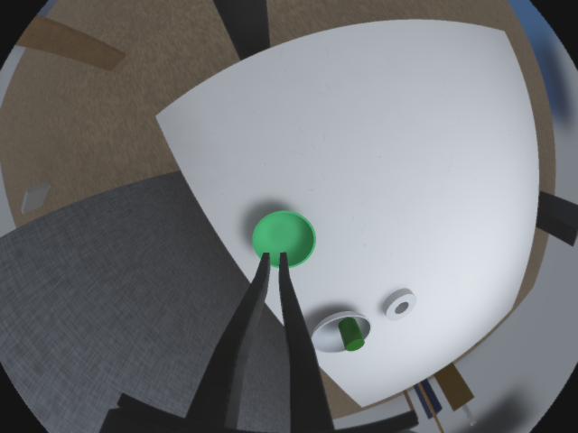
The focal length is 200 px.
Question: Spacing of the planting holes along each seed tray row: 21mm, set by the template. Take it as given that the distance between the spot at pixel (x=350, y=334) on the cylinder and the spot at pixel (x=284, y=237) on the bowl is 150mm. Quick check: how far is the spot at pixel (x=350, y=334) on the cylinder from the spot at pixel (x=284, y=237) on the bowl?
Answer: 150mm

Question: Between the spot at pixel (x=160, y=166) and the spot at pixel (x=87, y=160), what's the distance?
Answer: 582mm

